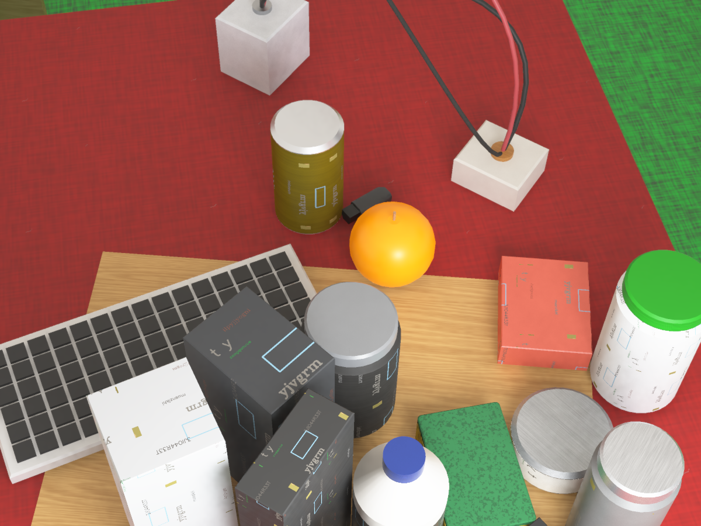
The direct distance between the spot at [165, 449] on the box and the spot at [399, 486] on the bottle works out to 17cm.
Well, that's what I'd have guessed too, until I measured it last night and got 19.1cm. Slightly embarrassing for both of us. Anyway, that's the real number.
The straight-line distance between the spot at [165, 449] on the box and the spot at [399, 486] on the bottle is 19.1cm.
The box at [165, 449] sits 83.6cm from the camera.
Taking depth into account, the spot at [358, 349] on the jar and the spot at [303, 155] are 23.9cm apart.
